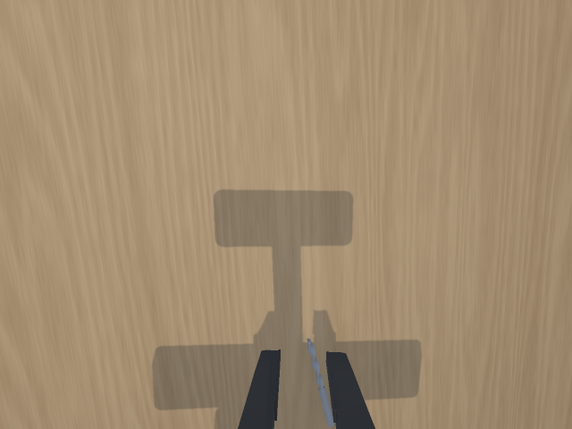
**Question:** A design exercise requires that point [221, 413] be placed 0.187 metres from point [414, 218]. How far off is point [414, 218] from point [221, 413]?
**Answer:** Approximately 0.173 metres.

